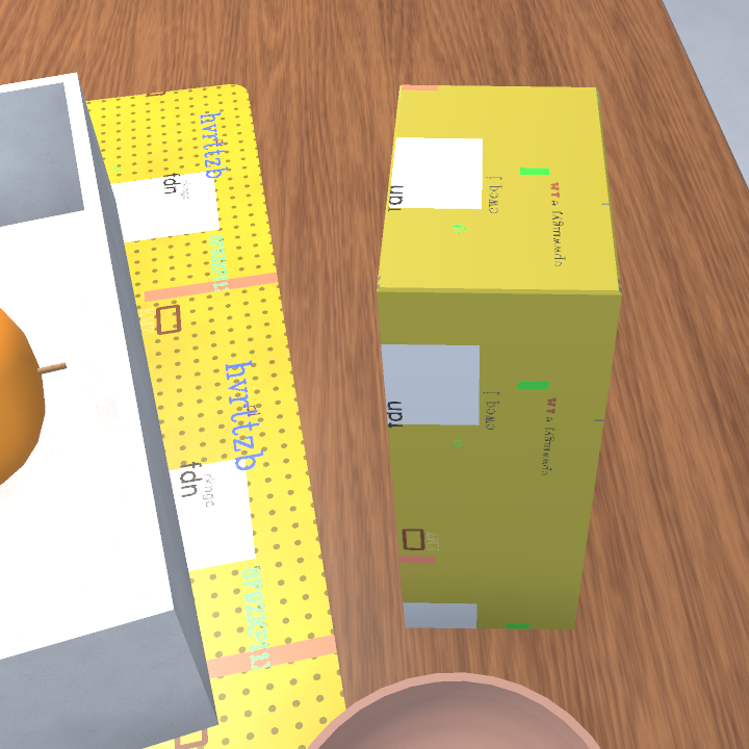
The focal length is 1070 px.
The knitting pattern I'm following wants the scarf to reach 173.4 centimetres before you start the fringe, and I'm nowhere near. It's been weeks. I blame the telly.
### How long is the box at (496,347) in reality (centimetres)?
Around 18.8 centimetres

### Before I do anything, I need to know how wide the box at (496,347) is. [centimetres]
Around 6.1 centimetres

